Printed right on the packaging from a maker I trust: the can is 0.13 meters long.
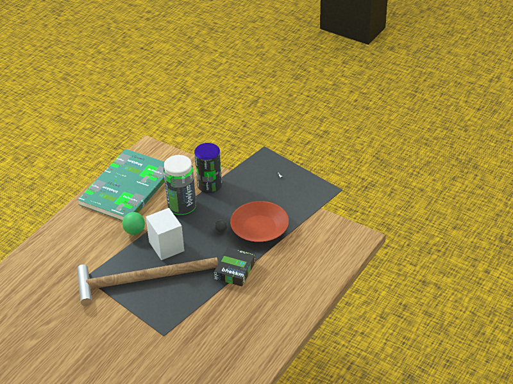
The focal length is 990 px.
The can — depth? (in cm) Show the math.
Real span ≈ 13.0 cm (your figure)
Edges: (206, 142), (209, 192)
Span in the image = √((209 - 206)² + (192 - 142)²) = 50 px
Distance from the camera = focal length × real span / span in the image = 990 × 13.0 / 50 = 257.4 cm
